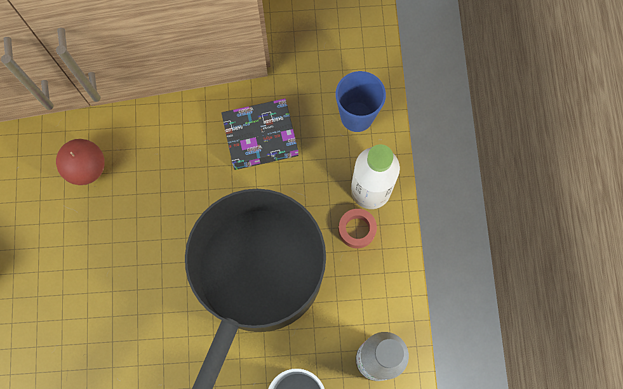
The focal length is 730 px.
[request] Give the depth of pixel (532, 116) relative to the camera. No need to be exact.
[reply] 54 inches
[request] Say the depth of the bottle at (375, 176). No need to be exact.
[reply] 35 inches
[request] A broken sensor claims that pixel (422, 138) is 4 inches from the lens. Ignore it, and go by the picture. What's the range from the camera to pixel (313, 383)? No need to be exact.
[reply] 36 inches
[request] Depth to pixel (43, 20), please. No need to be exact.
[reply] 31 inches
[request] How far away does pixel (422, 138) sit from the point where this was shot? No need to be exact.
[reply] 71 inches
